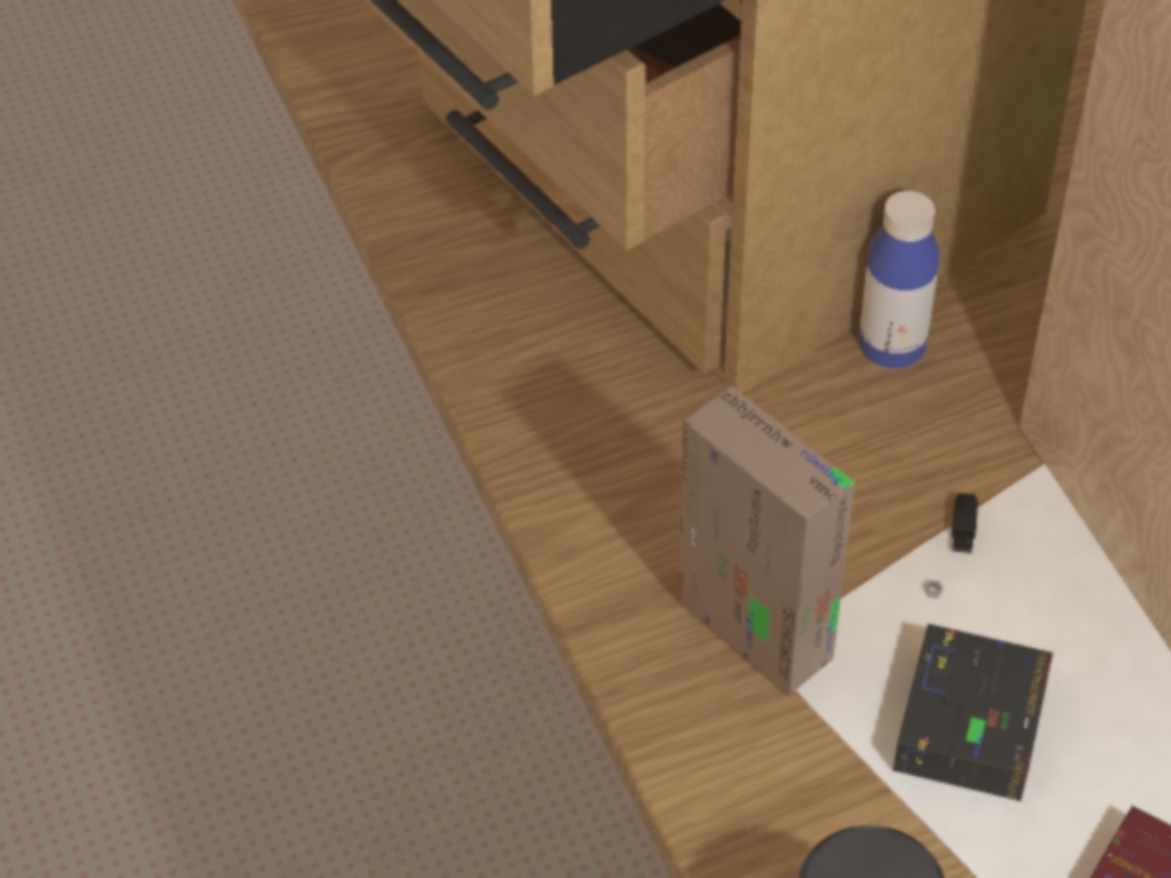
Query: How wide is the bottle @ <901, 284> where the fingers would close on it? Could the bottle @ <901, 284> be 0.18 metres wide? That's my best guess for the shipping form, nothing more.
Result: About 0.04 metres.
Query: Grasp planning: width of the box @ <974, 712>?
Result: Something like 0.07 metres.
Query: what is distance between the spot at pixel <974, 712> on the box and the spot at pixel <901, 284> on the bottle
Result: Somewhere around 0.29 metres.
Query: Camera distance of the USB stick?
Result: Somewhere near 1.41 metres.
